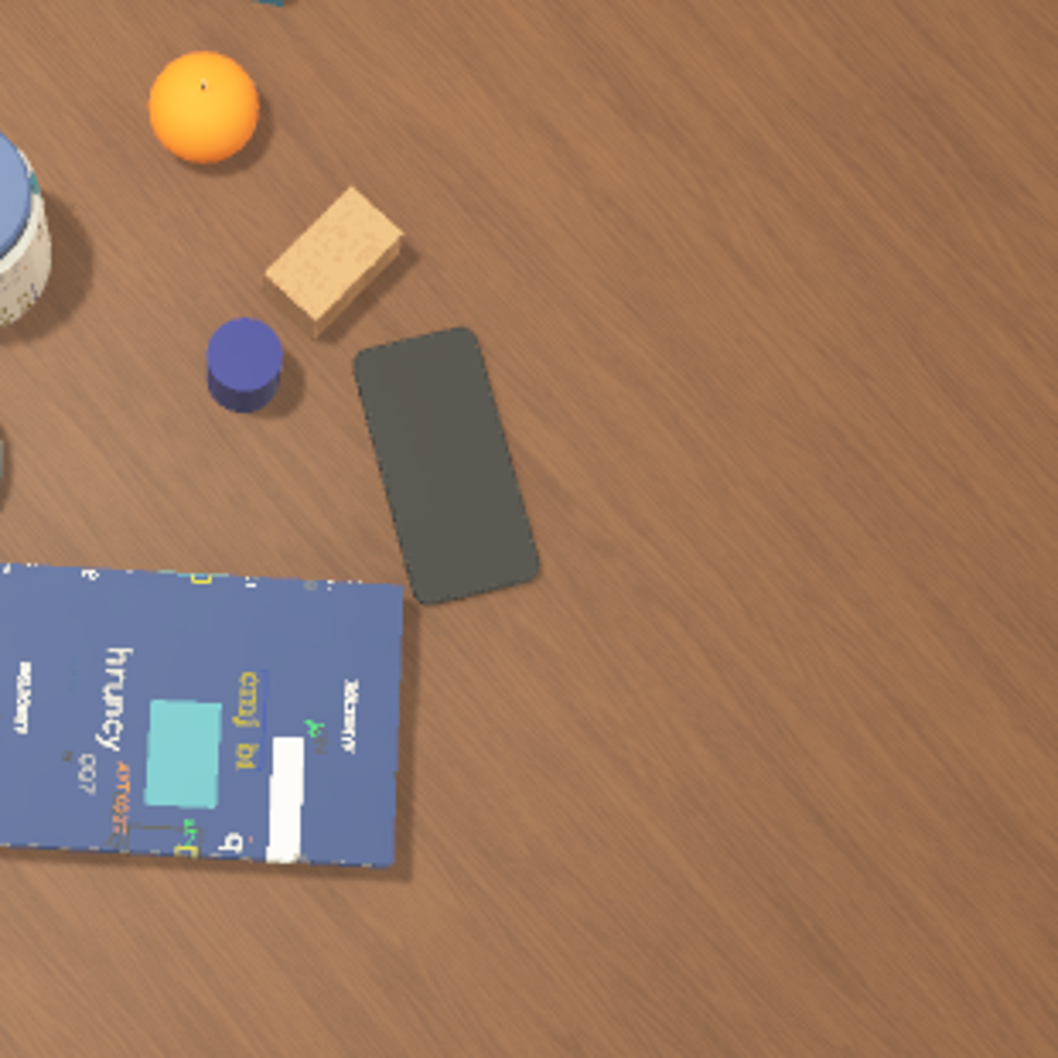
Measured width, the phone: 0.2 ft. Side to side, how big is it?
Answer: 0.2 ft
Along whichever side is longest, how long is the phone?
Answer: 0.4 ft end to end.
